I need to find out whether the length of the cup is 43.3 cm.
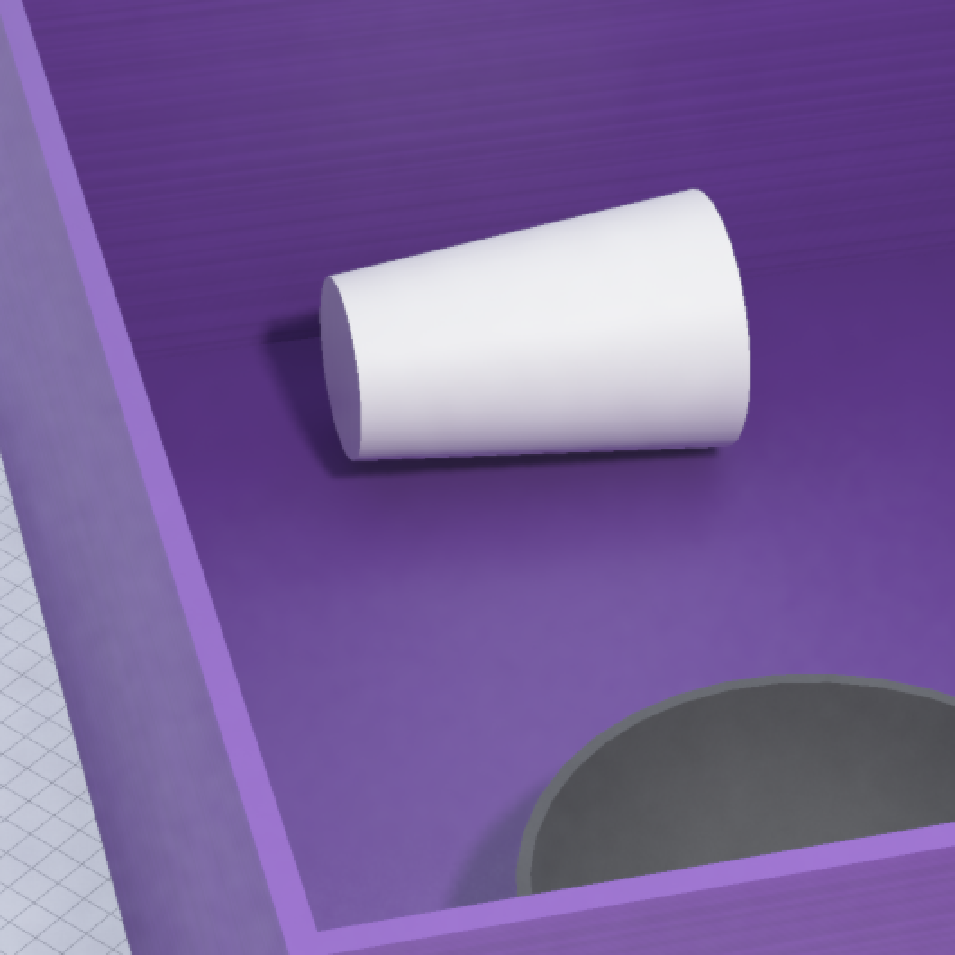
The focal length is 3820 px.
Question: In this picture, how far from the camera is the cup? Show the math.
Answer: True span ≈ 10.8 cm
Edge pixels: (325, 365), (744, 313)
Span in the image = √((744 - 325)² + (365 - 313)²) = 422 px
Distance from the camera = focal length · true span / span in the image = 3820 · 10.8 / 422 = 97.8 cm
